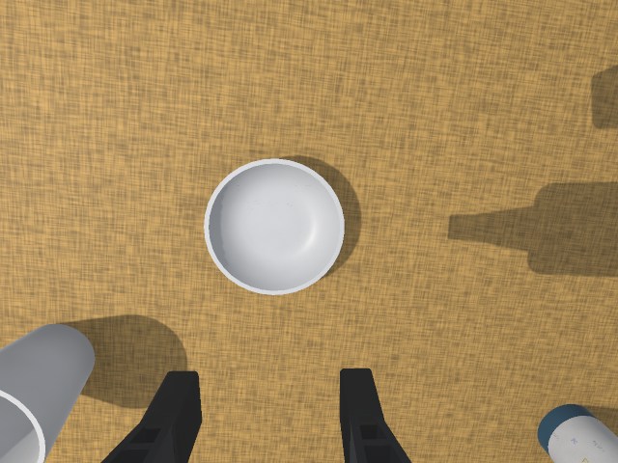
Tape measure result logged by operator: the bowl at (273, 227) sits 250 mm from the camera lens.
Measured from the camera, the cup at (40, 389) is 202 mm away.
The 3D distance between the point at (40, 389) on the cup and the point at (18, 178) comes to 114 mm.
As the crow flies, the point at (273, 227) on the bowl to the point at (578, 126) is 186 mm.
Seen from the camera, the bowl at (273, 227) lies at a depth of 250 mm.
